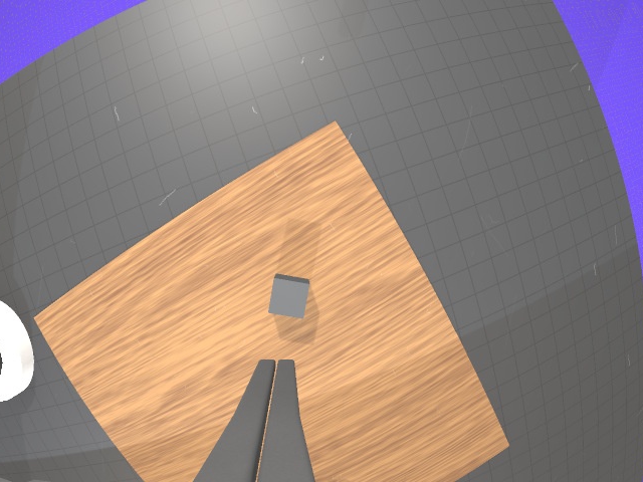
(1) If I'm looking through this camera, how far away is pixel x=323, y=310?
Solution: About 0.266 m from the camera.
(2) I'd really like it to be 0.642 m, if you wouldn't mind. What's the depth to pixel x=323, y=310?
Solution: Around 0.266 m.
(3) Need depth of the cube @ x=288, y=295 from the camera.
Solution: The depth is 0.241 m.
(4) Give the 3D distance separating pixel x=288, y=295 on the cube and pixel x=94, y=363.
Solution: The distance is about 0.167 m.
